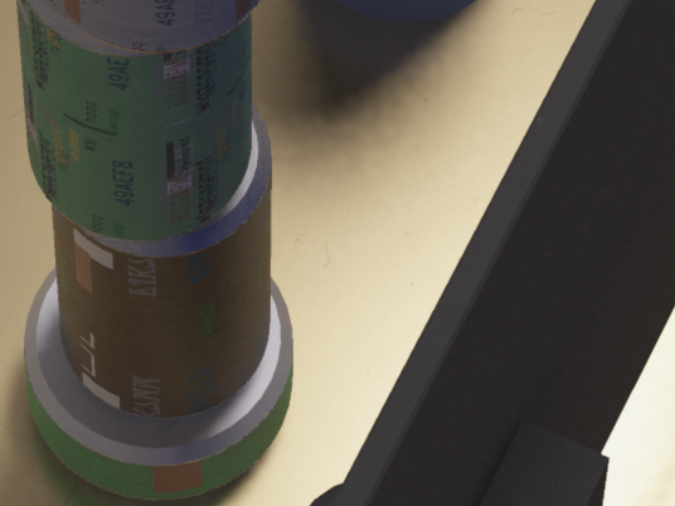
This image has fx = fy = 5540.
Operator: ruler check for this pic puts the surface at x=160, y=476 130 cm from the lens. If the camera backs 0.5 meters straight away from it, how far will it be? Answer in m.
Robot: Going by the figure you gave, it's 1.8 meters.
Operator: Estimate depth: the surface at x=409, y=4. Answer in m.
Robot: Depth: 1.37 meters.
